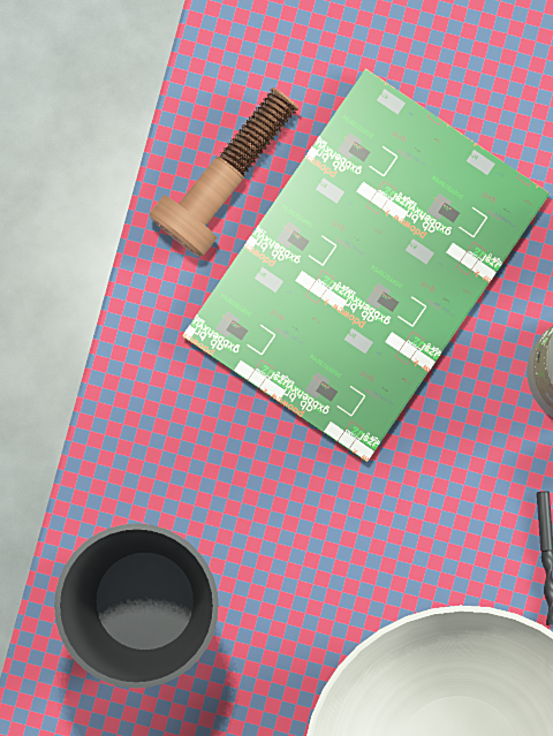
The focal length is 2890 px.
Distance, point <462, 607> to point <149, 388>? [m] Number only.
0.22
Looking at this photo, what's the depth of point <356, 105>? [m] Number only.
1.6
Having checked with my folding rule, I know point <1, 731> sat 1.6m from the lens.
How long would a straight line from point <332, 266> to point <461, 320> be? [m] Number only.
0.08
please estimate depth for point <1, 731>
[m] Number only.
1.6
